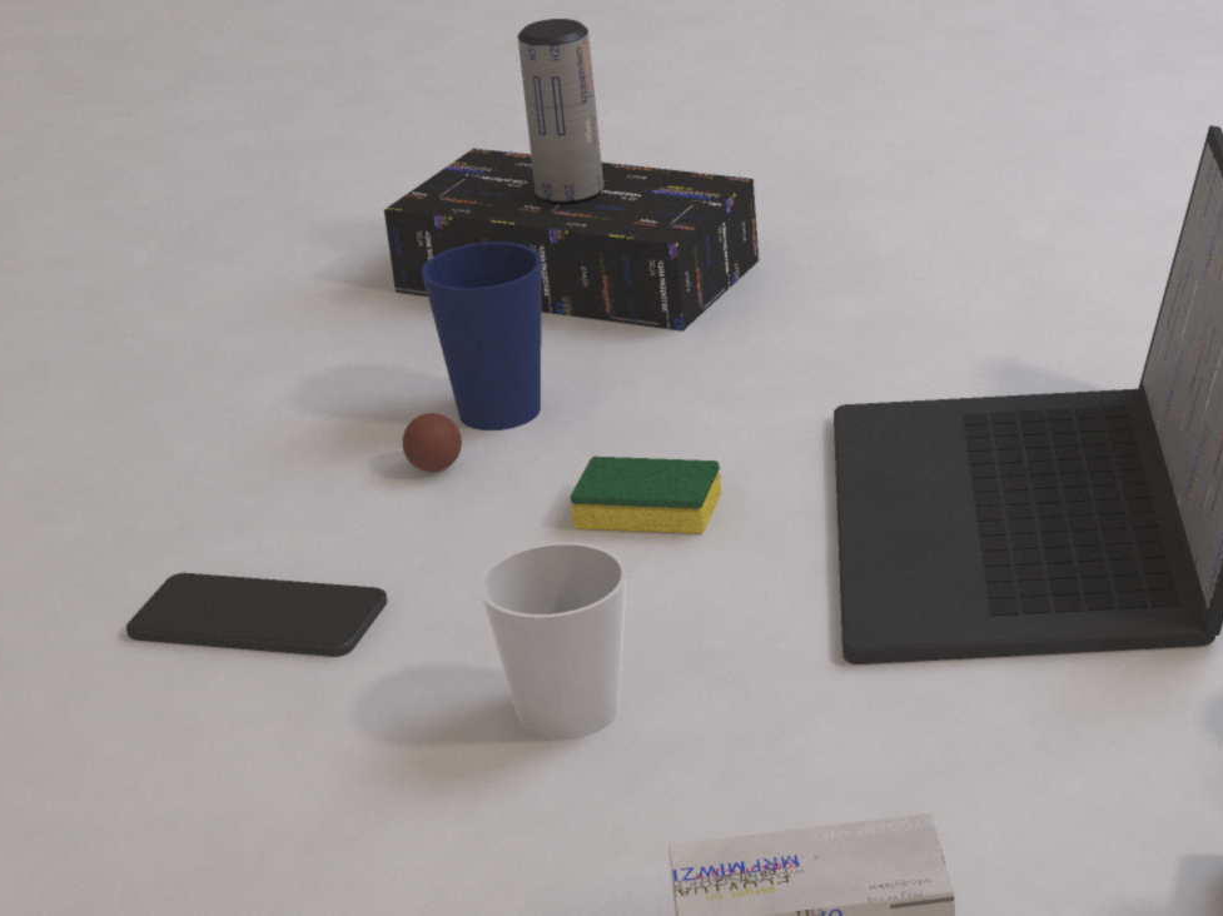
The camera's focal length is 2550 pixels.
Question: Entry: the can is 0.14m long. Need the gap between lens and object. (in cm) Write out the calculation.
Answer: Actual size ≈ 14.0 cm (as stated)
Endpoints: (551, 19), (570, 204)
Size in the image = √((570 − 551)² + (204 − 19)²) = 186 px
Depth = focal length × actual size ÷ size in the image = 2550 × 14.0 ÷ 186 = 191.9 cm
